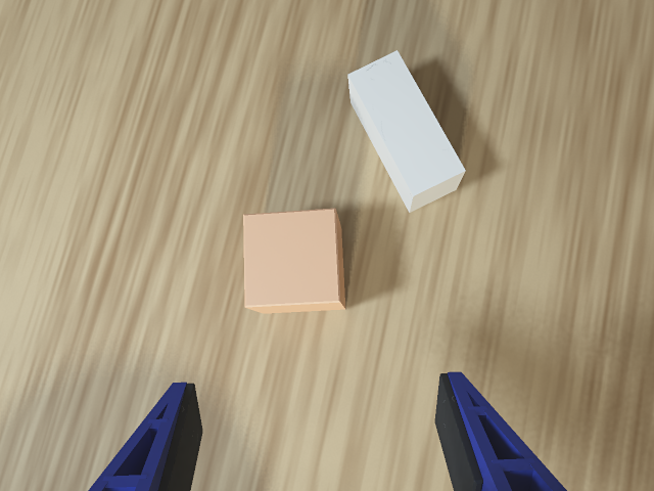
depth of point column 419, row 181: 228 millimeters
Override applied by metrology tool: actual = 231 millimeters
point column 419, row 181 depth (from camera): 231 millimeters
